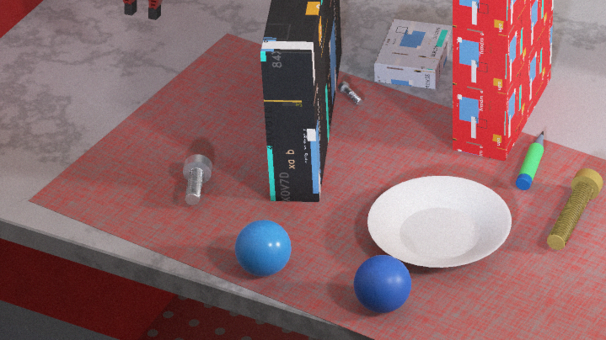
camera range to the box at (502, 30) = 2 m
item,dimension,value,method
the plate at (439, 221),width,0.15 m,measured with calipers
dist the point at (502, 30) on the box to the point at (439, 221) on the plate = 0.21 m
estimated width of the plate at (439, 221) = 0.15 m
